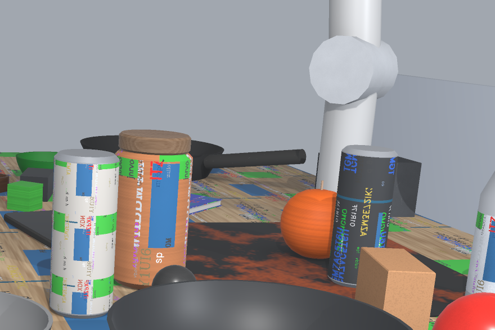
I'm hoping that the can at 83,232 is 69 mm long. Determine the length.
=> Roughly 138 mm
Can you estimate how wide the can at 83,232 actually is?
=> Roughly 51 mm
